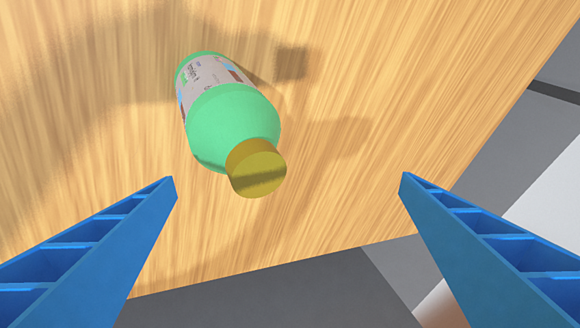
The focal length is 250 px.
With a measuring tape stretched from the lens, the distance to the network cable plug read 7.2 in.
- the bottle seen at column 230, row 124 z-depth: 5.3 in
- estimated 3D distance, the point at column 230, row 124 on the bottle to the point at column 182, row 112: 2.1 in
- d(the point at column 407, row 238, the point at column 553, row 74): 70.7 in
